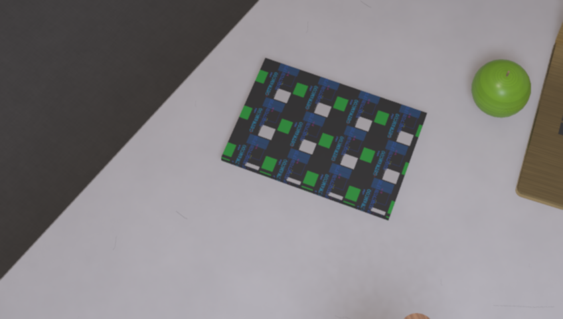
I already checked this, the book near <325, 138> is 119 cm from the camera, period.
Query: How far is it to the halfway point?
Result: 59.5 cm
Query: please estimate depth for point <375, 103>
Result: 120.9 cm
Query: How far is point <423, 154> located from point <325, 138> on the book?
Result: 12 cm
